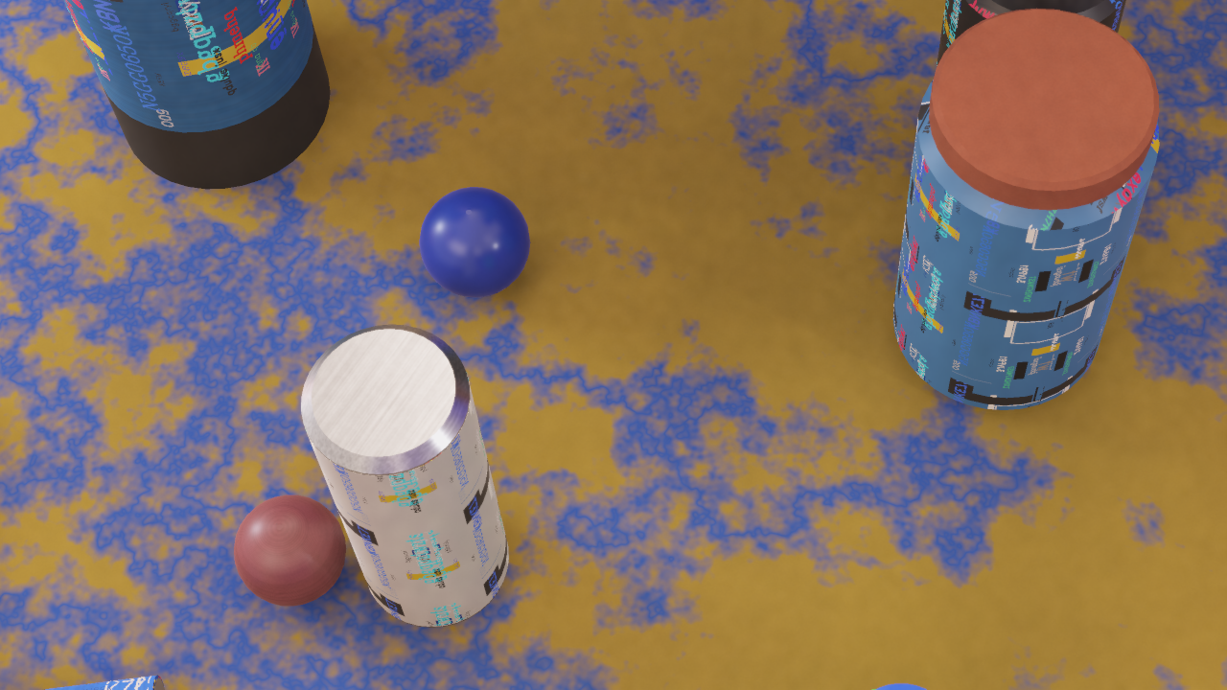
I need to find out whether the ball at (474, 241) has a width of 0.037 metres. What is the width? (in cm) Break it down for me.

Depth ≈ 78.7 cm
Edges: (431, 274), (518, 209)
Span in pixels = √((518 - 431)² + (274 - 209)²) = 109 px
Focal length ≈ 2060 px
Real span = depth · span in pixels / focal length = 78.7 · 109 / 2060 = 4.2 cm
